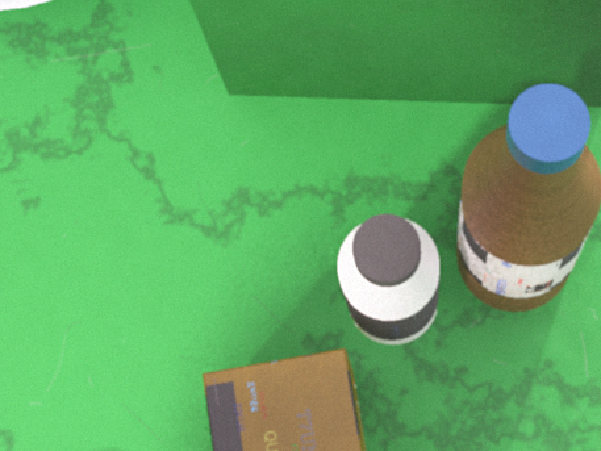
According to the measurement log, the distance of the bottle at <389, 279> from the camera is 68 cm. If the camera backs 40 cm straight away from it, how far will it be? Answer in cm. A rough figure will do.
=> Going by the figure you gave, it's 108 cm.
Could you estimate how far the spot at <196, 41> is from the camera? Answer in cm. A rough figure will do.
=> Depth: 86 cm.
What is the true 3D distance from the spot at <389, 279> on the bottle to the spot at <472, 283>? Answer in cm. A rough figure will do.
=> Straight line: 12 cm.
